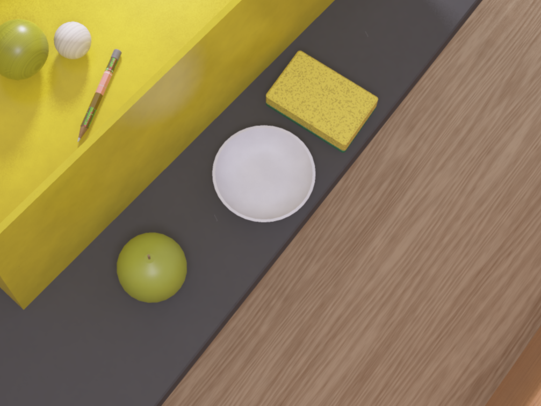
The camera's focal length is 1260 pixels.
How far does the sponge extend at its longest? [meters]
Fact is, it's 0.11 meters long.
From what you told me, 0.11 meters.
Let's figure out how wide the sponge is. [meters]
0.07 meters
